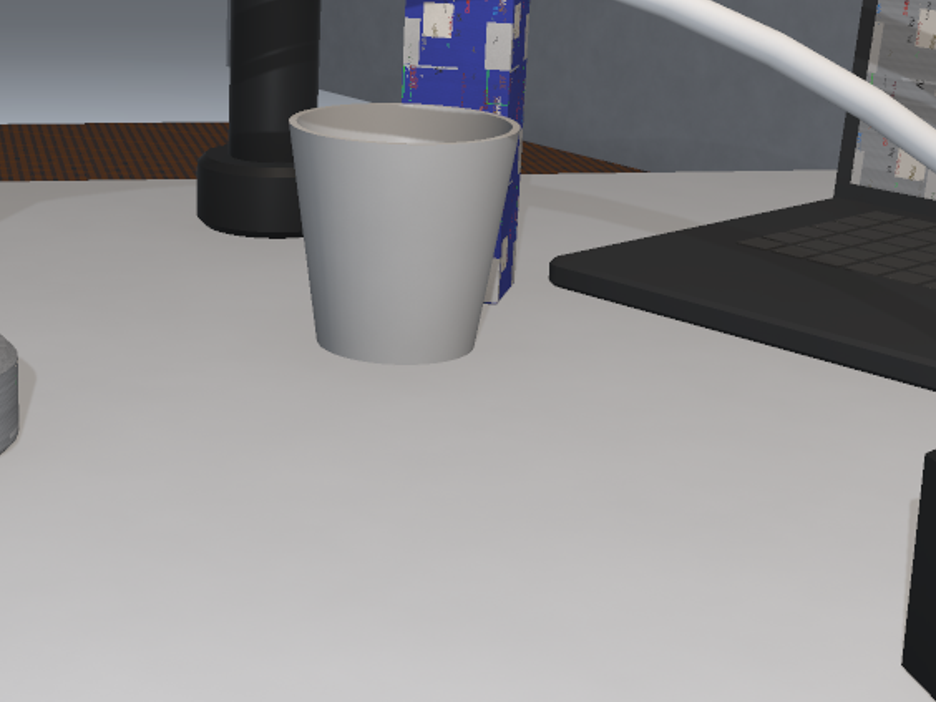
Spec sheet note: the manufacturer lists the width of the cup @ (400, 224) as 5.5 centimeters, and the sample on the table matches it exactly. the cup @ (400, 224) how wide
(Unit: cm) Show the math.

True span = 5.5 cm, as given
Answer: 5.5 cm
